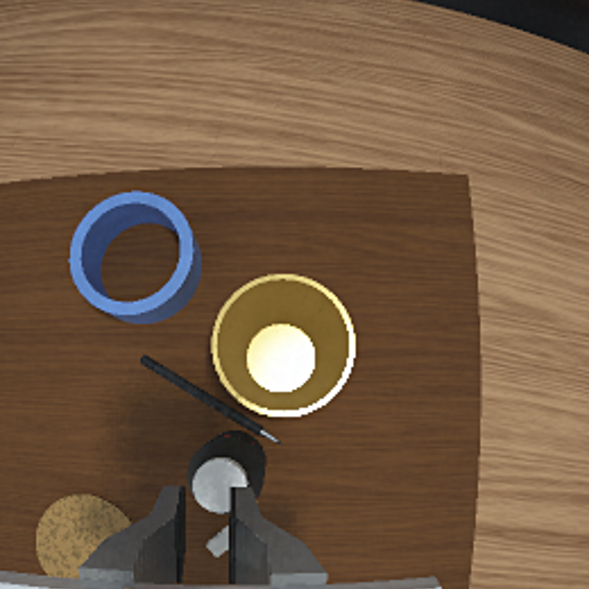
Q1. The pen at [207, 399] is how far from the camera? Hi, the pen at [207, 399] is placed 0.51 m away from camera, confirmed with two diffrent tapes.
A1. 0.51 m

